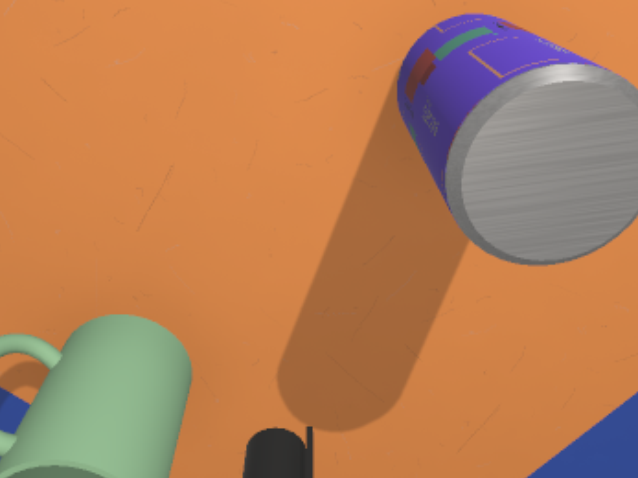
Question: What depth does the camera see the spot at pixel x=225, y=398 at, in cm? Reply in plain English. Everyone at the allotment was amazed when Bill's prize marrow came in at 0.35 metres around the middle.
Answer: The spot at pixel x=225, y=398 sits about 38.8 centimetres away.

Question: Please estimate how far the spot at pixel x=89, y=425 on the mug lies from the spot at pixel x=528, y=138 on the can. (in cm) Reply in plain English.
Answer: Just about 21.4 centimetres.

